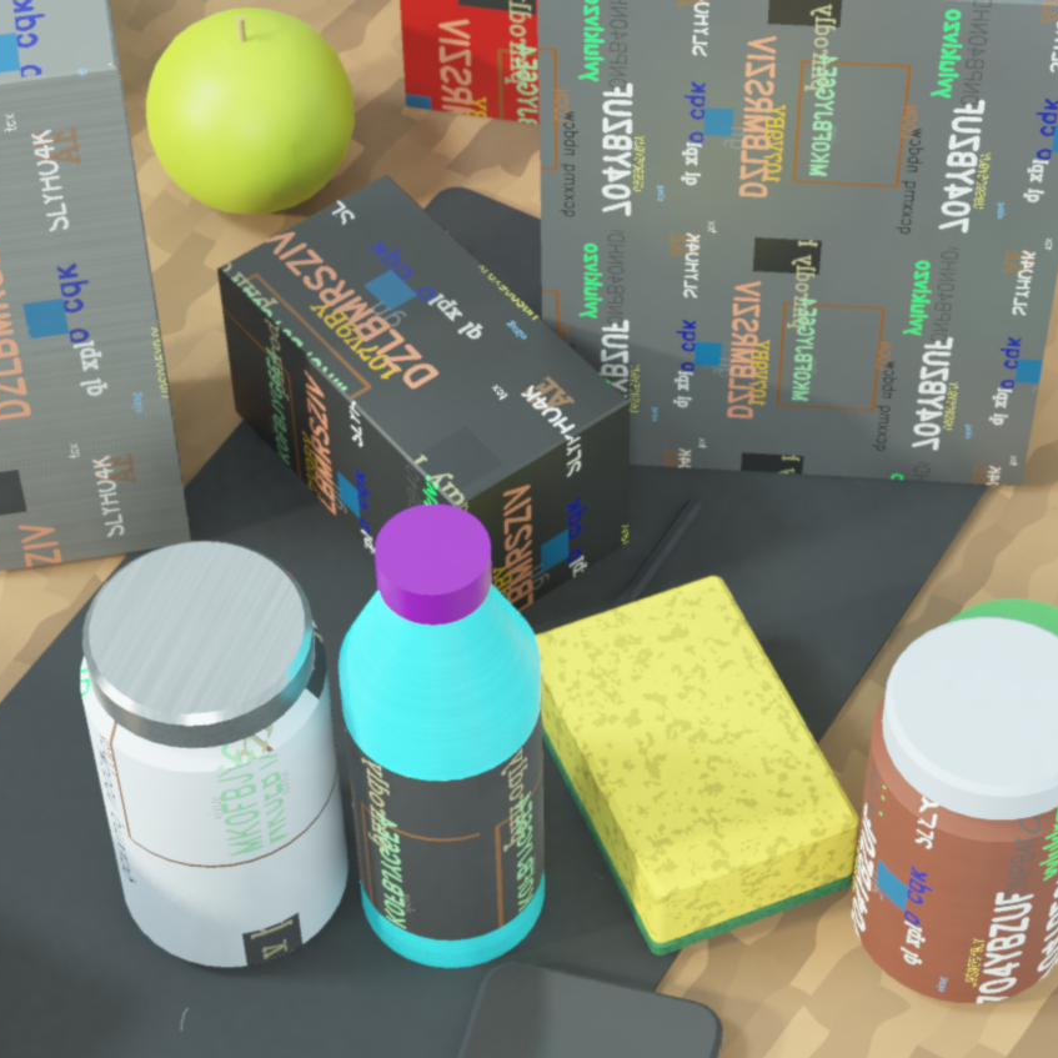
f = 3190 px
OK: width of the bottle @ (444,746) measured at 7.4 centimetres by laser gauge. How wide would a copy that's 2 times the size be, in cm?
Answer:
14.8 centimetres
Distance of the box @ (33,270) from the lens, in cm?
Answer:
129.4 centimetres
